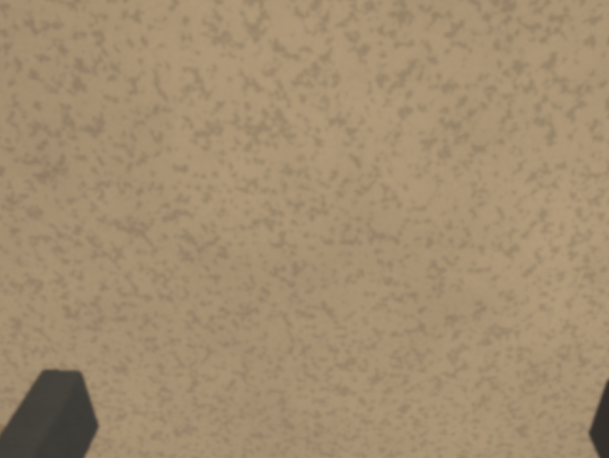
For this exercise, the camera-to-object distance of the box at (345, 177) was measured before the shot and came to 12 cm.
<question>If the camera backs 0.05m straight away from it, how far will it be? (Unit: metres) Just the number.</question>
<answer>0.17</answer>
